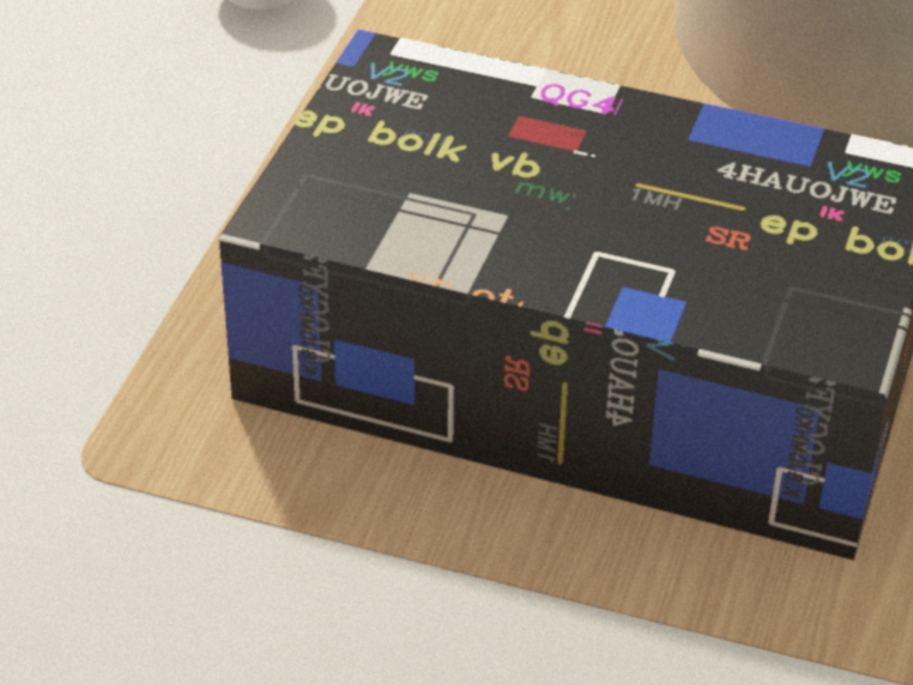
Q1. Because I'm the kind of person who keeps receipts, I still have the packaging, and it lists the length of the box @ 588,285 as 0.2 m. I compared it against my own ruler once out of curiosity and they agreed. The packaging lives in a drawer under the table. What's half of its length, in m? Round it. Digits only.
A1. 0.1

